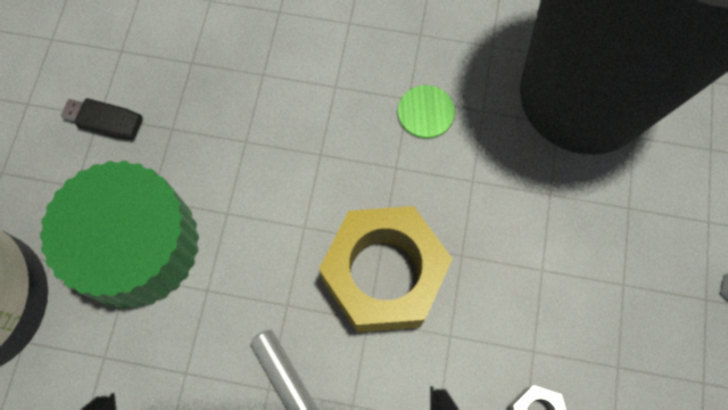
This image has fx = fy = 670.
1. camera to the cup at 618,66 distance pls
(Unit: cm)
18.6
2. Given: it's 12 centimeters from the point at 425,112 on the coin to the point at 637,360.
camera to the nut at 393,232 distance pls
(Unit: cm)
23.6
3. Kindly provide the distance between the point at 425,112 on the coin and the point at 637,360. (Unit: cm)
12
